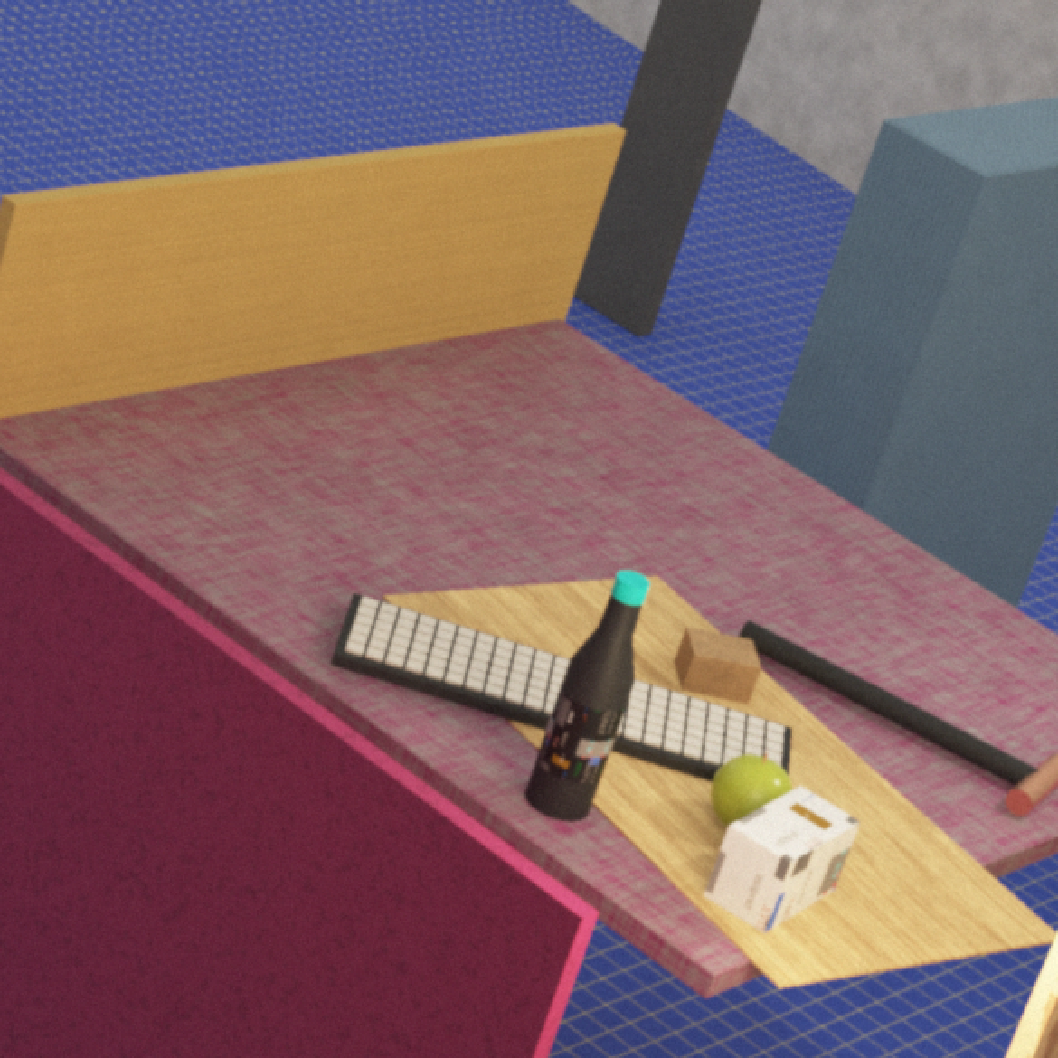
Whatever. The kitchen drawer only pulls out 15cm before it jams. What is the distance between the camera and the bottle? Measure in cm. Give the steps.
Real span ≈ 23.6 cm
Edges: (552, 816), (636, 571)
Span in the image = √((636 − 552)² + (816 − 571)²) = 259 px
Focal length ≈ 3690 px
Depth = focal length × real span ÷ span in the image = 3690 × 23.6 ÷ 259 = 336.2 cm
